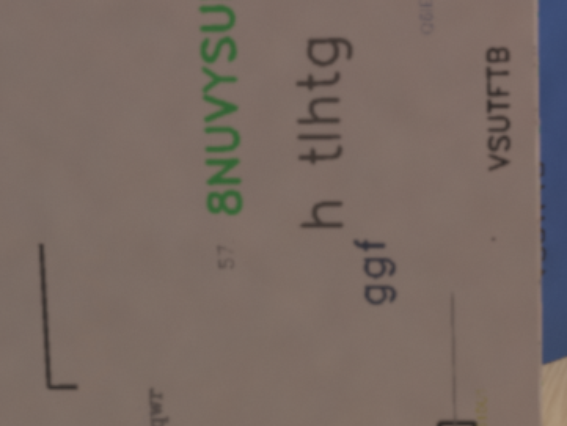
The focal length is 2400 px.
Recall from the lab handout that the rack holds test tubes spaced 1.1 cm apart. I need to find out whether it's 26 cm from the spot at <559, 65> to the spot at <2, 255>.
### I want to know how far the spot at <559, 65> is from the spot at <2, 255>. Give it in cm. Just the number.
30.6

